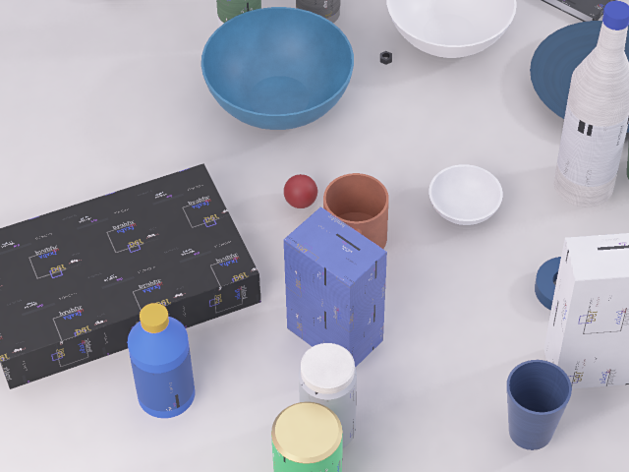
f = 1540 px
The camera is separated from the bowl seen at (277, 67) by 2.1 m.
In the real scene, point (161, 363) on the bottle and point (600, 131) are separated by 0.6 m, point to point.
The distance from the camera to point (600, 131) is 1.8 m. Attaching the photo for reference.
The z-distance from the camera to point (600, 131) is 1.8 m.
